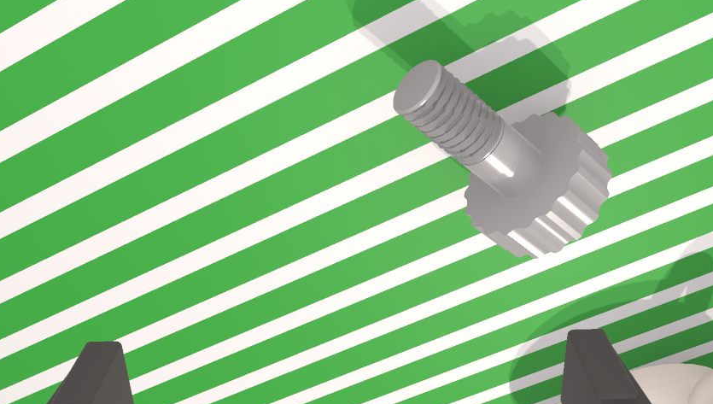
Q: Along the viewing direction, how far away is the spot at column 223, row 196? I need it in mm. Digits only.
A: 211
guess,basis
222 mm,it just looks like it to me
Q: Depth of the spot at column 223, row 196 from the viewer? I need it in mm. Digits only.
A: 211
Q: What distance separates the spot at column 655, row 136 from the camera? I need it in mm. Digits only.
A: 212
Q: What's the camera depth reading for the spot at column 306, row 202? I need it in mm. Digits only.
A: 215
